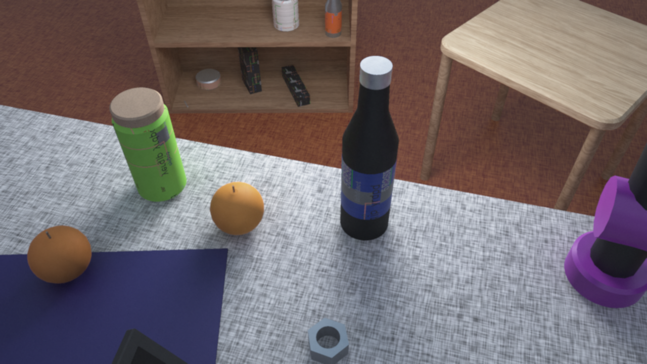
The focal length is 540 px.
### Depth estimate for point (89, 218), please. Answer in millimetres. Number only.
680

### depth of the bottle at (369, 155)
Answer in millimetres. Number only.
552

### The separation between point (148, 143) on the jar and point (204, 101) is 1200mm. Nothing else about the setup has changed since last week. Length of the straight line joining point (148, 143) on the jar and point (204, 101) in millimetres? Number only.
1200

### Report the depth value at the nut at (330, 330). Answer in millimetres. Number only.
538

